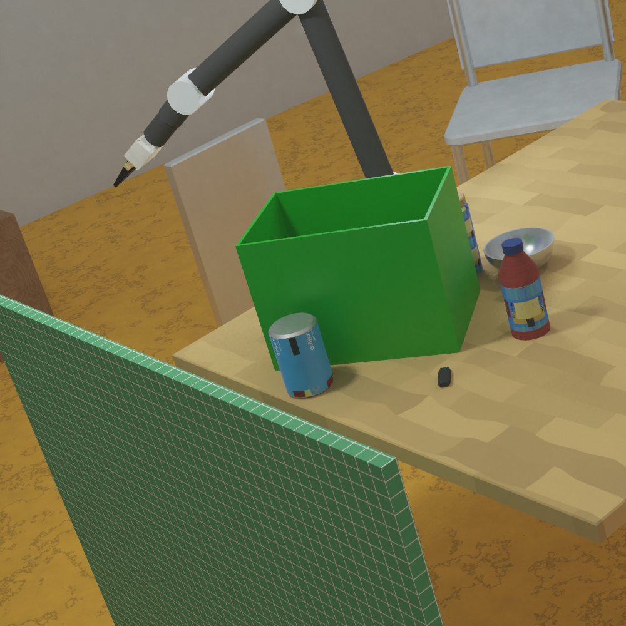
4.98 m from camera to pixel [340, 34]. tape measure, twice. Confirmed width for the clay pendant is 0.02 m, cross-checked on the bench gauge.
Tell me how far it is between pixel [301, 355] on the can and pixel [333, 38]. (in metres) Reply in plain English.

In the real scene, pixel [301, 355] on the can and pixel [333, 38] are separated by 0.52 m, point to point.

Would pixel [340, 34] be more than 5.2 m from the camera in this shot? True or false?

false

